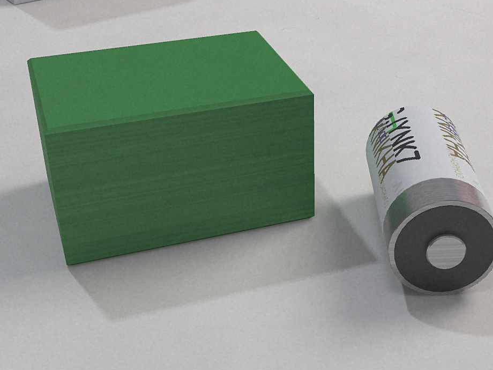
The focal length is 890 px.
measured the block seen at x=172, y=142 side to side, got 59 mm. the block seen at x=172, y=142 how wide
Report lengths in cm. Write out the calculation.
Actual size: about 5.9 cm, as given
Answer: 5.9 cm
